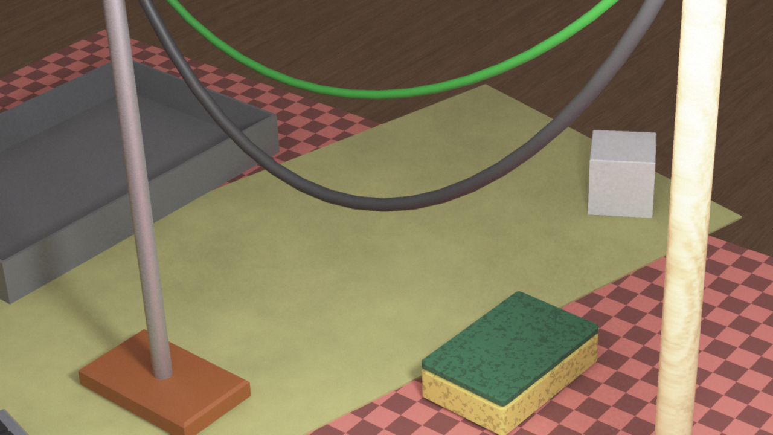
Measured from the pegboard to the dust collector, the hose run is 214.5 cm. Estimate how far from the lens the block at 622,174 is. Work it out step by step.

Real span ≈ 4.8 cm
Edges: (589, 172), (654, 175)
Span in the image = √((654 - 589)² + (175 - 172)²) = 65 px
Focal length ≈ 1610 px
Distance from the camera = focal length × real span / span in the image = 1610 × 4.8 / 65 = 118.9 cm
